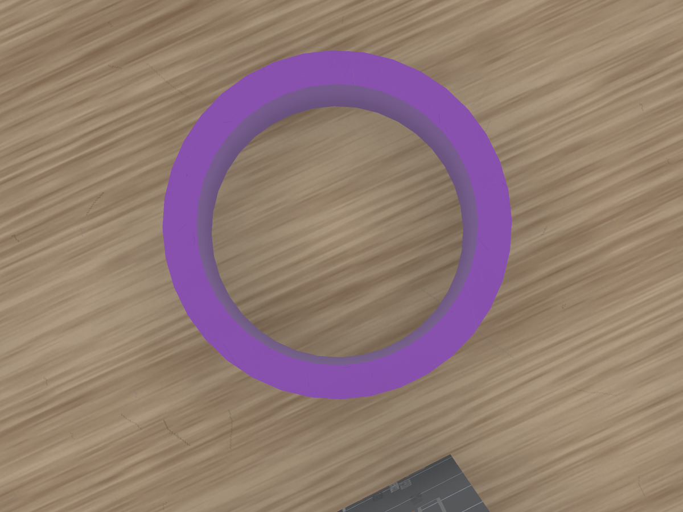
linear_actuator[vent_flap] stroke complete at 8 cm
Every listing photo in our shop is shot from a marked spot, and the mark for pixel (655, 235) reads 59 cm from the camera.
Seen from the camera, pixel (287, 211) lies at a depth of 59 cm.
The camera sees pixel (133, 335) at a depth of 59 cm.
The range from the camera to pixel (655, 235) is 59 cm.
